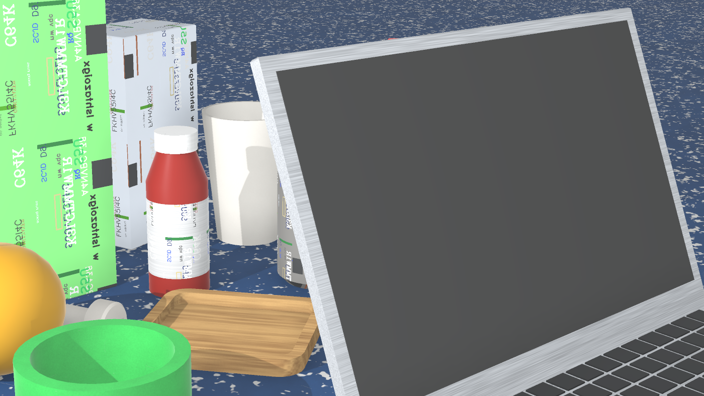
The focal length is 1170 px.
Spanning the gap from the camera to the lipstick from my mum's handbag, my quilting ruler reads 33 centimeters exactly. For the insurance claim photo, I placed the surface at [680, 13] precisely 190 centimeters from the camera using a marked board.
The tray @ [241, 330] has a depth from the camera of 62 centimeters.
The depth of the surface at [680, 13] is 190 centimeters.
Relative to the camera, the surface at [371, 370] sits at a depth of 50 centimeters.
